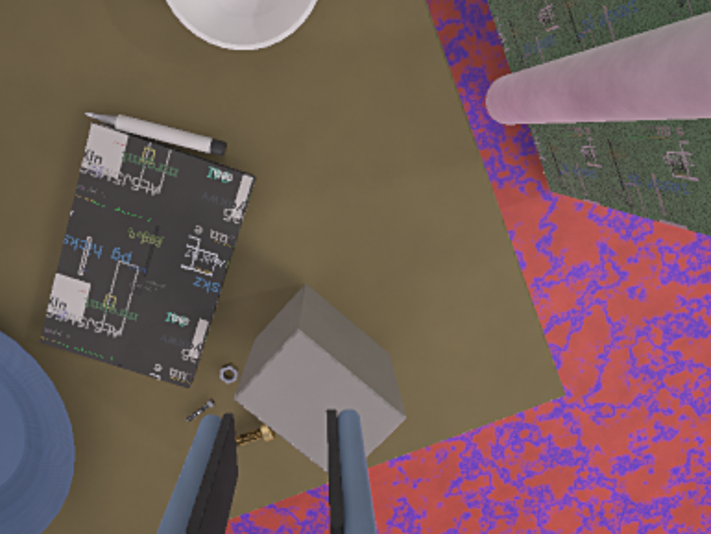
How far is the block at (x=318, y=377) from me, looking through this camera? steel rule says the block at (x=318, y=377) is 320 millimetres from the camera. 320 millimetres.
